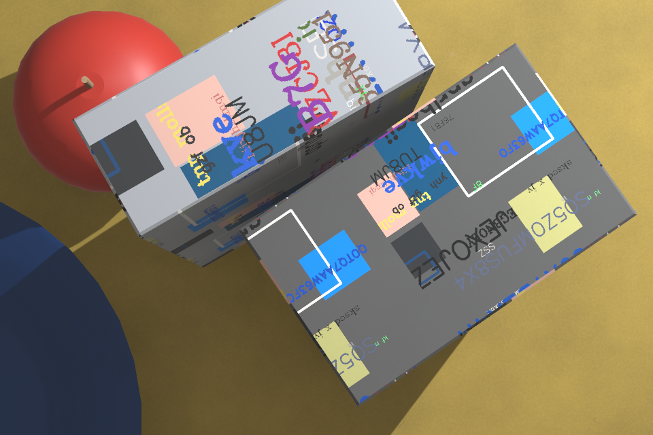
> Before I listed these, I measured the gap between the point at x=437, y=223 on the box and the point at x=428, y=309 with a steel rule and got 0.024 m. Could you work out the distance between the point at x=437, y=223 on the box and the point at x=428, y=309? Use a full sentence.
As the crow flies, the point at x=437, y=223 on the box to the point at x=428, y=309 is 0.024 m.
